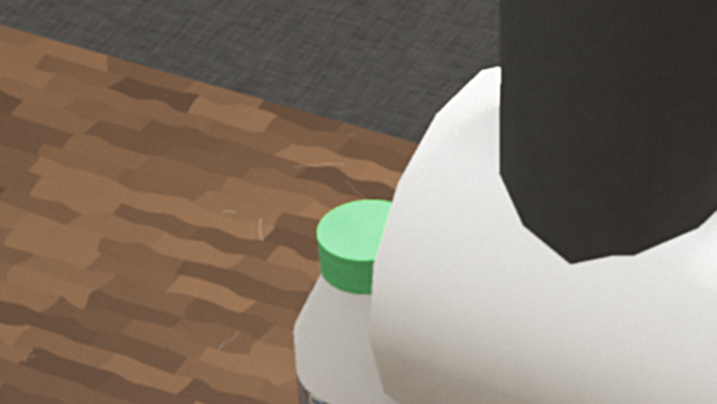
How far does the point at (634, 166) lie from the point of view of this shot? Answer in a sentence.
The point at (634, 166) sits 6.6 feet from the camera.

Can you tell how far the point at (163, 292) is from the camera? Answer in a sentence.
In camera coordinates, the point at (163, 292) has a depth of 7.7 feet.

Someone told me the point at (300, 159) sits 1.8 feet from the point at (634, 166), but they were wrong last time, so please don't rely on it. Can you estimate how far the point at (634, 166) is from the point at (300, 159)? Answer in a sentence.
Taking depth into account, the point at (300, 159) and the point at (634, 166) are 1.3 feet apart.

